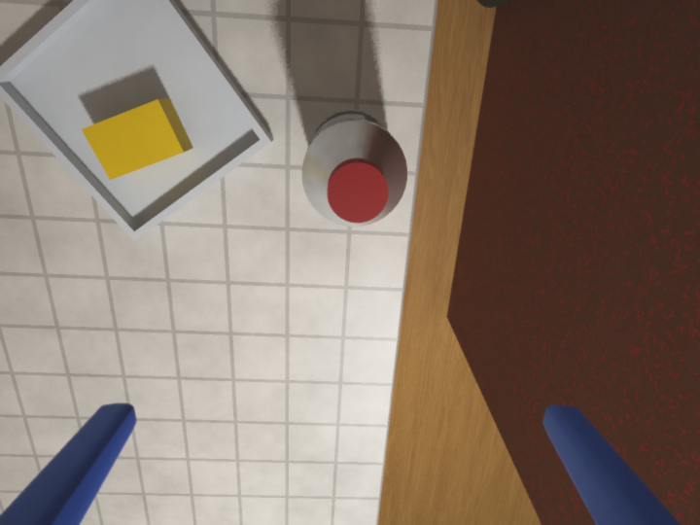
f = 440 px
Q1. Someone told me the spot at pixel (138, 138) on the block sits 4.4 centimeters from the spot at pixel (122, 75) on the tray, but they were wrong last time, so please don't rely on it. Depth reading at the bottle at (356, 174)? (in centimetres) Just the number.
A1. 21.2

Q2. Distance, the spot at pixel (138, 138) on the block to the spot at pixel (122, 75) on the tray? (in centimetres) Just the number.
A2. 4.9

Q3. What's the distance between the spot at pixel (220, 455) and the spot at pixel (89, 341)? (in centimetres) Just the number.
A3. 17.2

